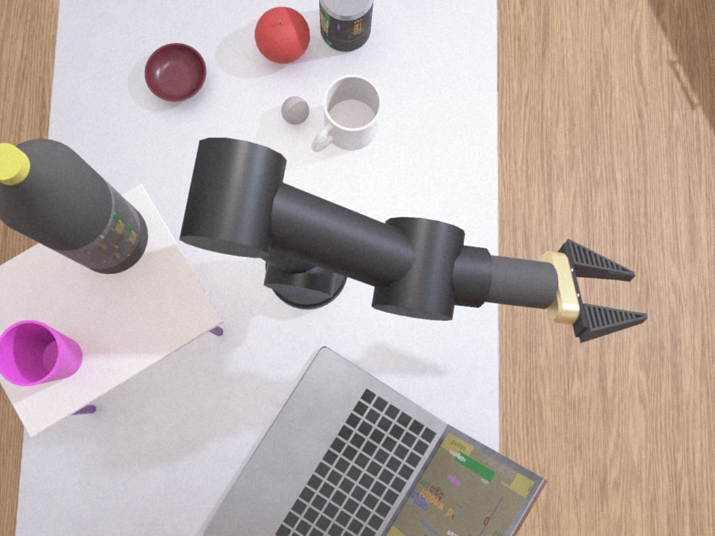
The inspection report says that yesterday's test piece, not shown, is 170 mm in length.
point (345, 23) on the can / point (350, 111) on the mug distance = 130 mm.
